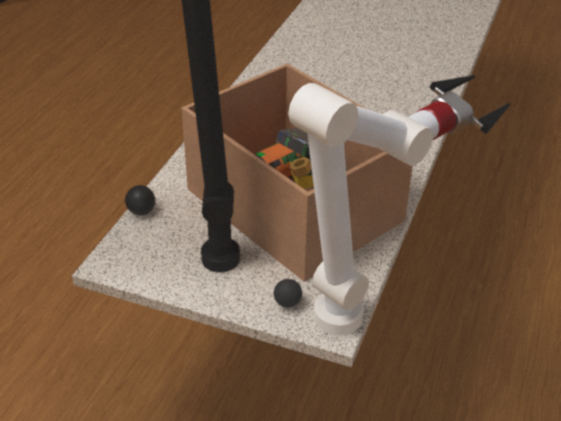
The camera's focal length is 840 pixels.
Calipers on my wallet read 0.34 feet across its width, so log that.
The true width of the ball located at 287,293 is 0.2 feet.
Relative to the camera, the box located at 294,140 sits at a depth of 5.8 feet.
